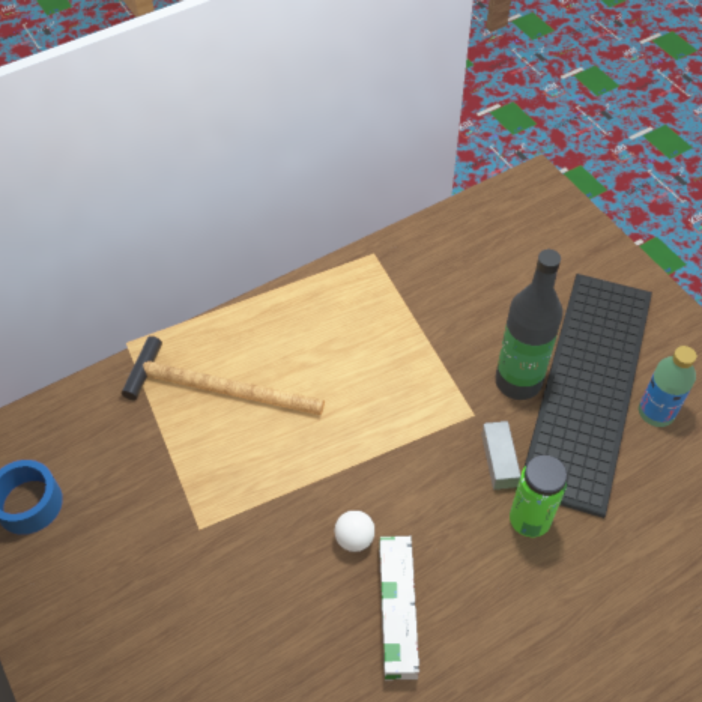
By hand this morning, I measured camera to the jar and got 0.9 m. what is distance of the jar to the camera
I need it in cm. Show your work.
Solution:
Distance from the camera = 90.0 cm (given)
Answer: 90.0 cm
